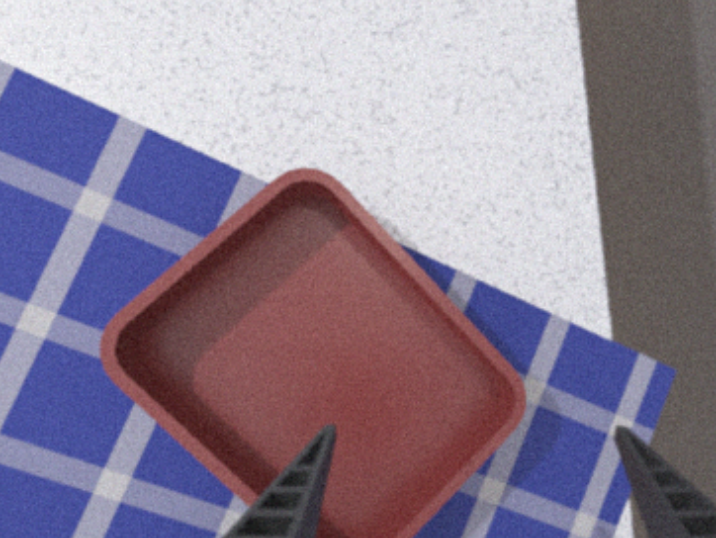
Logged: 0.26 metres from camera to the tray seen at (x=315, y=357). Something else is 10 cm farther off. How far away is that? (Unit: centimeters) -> 36
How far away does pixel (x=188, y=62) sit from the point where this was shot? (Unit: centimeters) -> 27.9
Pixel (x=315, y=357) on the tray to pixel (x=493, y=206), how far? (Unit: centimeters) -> 12.6
